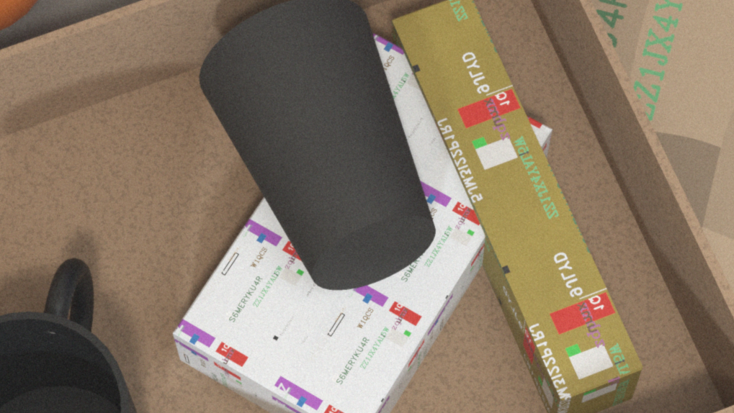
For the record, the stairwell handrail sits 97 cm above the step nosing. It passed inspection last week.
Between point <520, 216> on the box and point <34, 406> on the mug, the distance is 22 cm.
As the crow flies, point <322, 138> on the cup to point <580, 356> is 14 cm.
